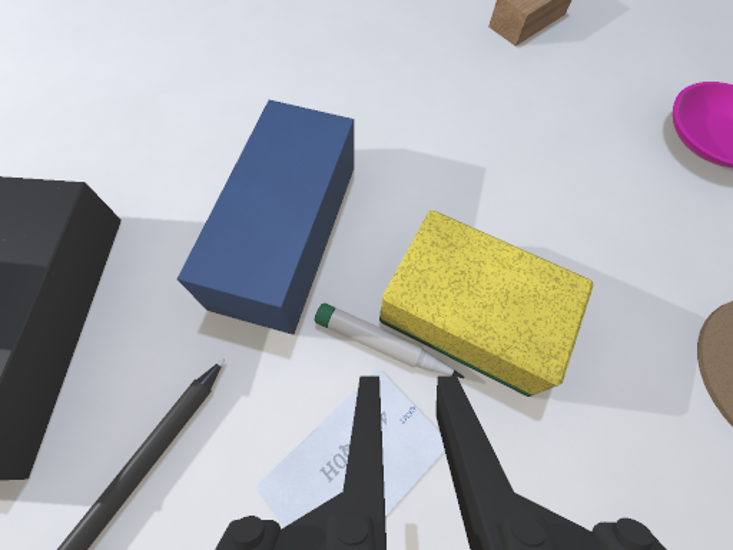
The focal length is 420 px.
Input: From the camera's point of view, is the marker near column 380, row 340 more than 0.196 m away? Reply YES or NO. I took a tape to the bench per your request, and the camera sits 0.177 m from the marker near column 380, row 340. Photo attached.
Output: NO
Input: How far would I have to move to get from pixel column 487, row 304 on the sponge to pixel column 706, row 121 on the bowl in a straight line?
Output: 0.197 m
